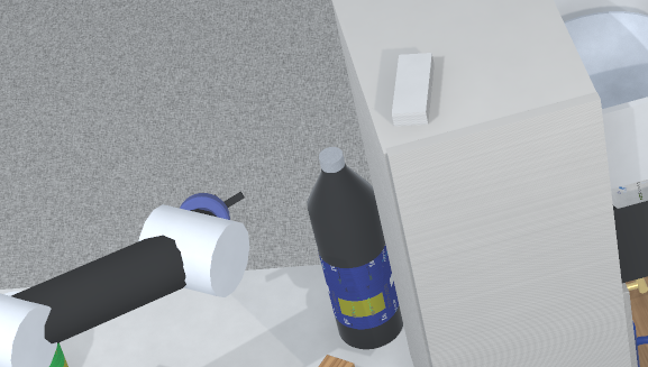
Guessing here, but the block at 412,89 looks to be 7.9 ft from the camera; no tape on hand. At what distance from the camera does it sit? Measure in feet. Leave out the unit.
7.1
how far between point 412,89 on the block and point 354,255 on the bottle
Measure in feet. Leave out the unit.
1.7
